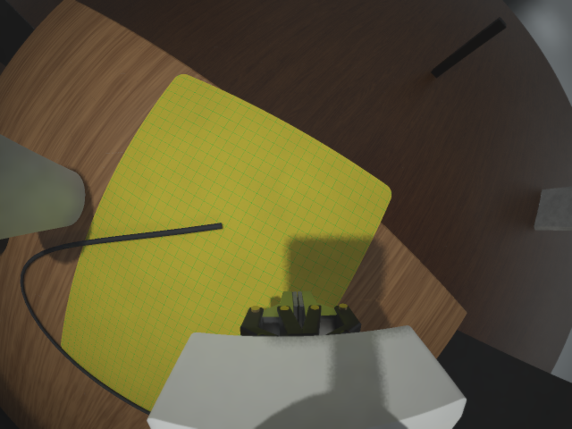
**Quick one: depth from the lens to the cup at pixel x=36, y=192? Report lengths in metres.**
Somewhere near 0.094 m.

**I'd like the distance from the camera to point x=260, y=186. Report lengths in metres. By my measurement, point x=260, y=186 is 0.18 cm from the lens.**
I think there's been a mix-up: it looks like 0.18 m, not 0.18 cm.

